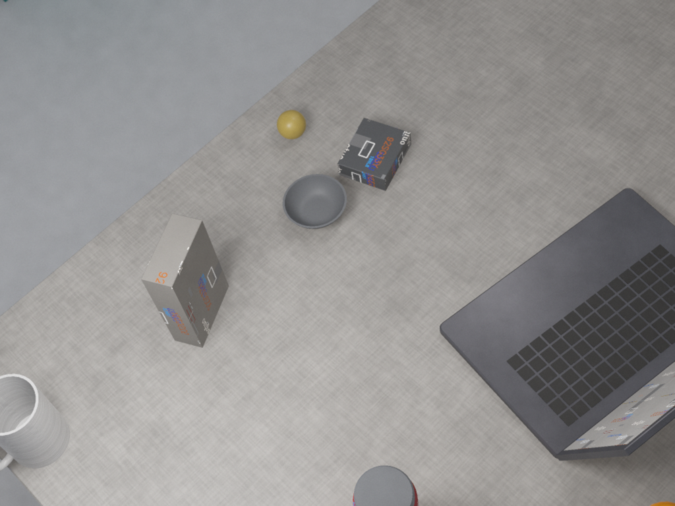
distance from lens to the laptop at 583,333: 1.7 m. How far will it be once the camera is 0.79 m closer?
That would be 0.91 m.
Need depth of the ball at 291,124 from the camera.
1.94 m.
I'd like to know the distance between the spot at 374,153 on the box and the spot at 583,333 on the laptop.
It comes to 0.5 m.
